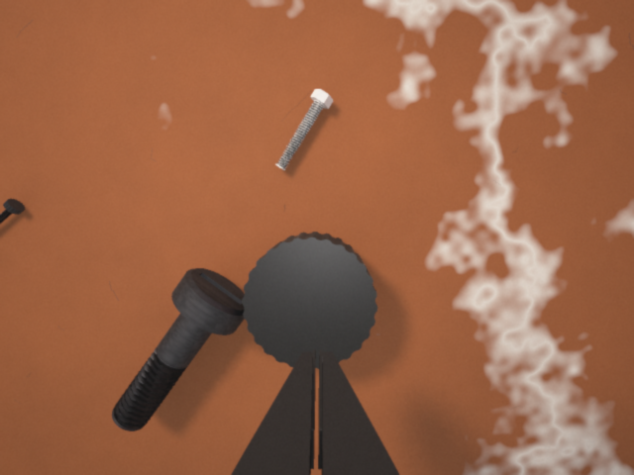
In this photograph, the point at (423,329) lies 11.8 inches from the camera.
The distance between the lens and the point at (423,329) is 11.8 inches.
